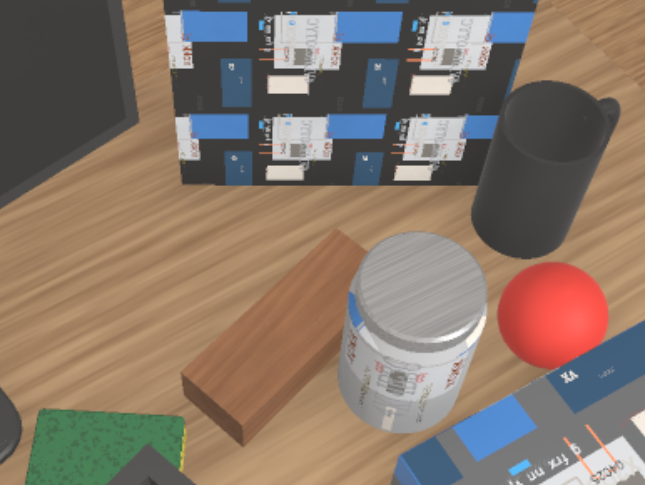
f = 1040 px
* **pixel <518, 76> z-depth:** 81 cm
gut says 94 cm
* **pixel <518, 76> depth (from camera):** 81 cm
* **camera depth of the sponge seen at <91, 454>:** 59.6 cm
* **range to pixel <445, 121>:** 68.8 cm
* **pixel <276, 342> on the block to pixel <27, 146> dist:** 18.8 cm
